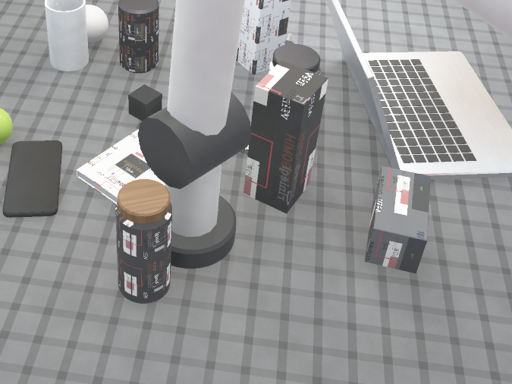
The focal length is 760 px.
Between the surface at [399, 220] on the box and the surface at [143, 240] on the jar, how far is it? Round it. 33 cm.
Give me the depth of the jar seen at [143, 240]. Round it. 83 cm.
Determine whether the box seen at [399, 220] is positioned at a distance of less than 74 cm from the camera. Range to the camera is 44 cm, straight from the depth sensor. Yes.
